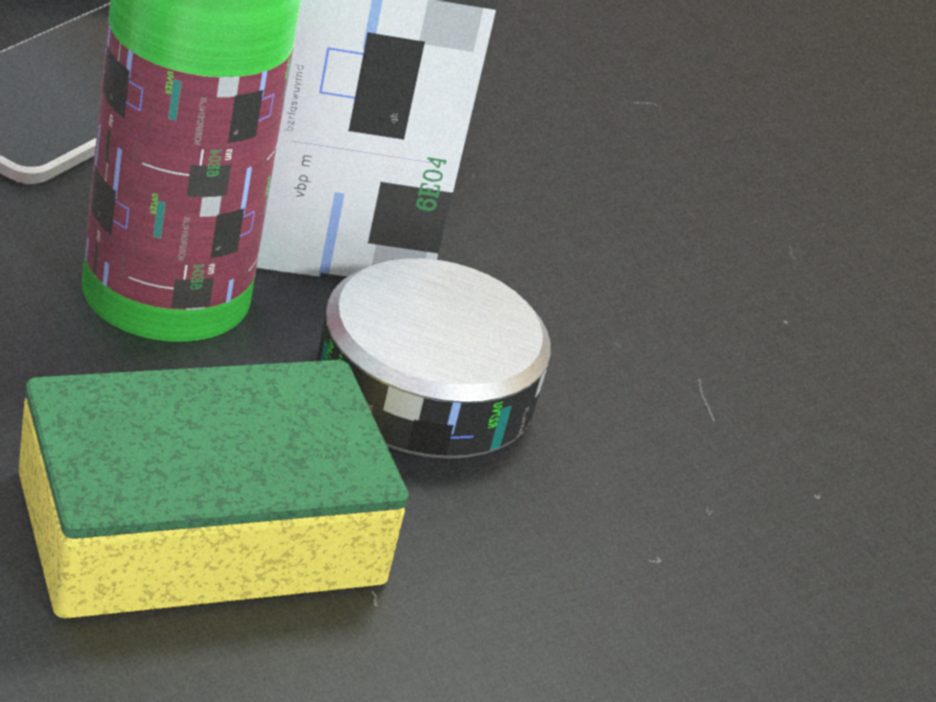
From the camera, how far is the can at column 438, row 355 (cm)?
68.8
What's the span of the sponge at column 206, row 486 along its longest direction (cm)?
12
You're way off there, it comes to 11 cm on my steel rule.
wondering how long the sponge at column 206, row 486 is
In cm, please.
11
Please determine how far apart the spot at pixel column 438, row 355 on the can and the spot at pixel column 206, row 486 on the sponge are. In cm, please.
11.1
